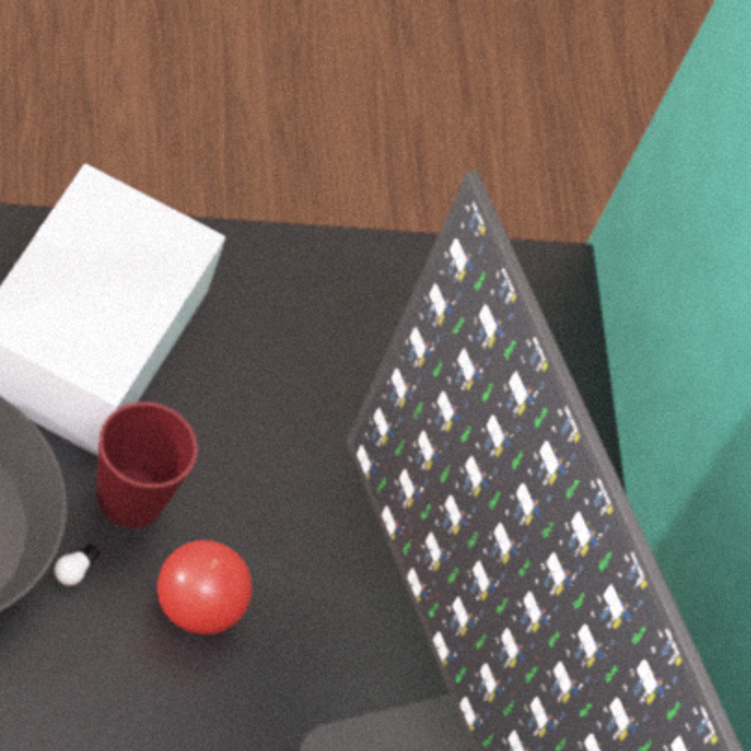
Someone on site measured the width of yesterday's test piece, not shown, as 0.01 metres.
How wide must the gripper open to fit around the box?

About 0.14 metres

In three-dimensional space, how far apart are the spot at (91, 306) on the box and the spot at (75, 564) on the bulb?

About 0.22 metres

